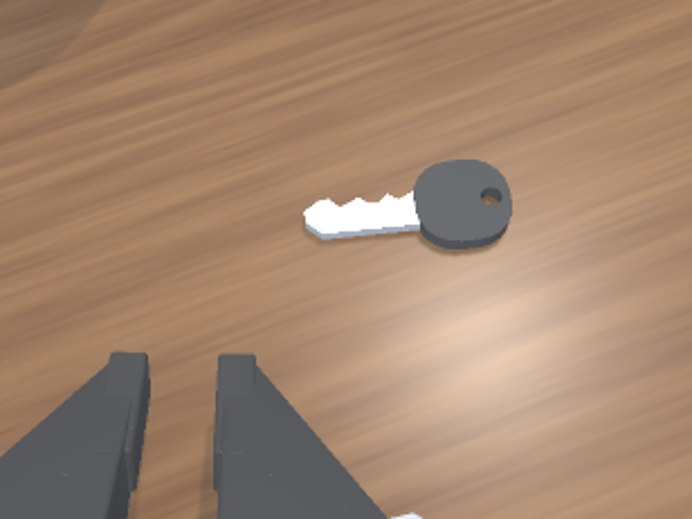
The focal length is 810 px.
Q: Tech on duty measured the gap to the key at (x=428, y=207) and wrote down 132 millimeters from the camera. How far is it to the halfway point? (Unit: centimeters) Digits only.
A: 6.6
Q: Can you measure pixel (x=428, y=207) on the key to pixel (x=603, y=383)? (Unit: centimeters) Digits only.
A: 3.7
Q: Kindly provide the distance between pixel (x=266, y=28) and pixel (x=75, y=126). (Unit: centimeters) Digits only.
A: 4
